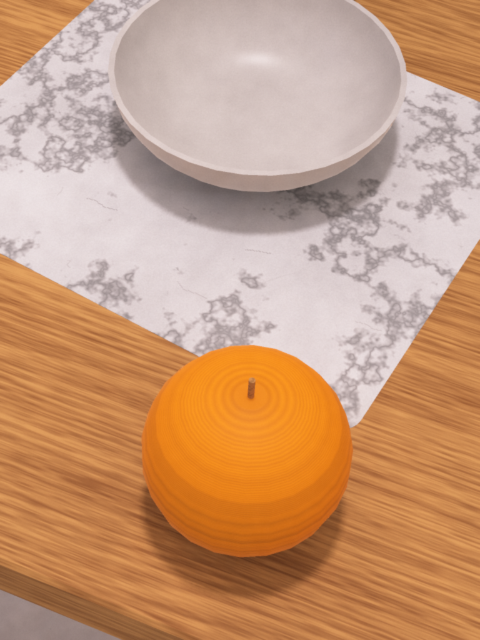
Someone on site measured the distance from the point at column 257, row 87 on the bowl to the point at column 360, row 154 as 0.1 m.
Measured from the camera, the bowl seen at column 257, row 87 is 0.67 m away.
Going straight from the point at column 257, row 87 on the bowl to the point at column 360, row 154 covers 0.1 m.
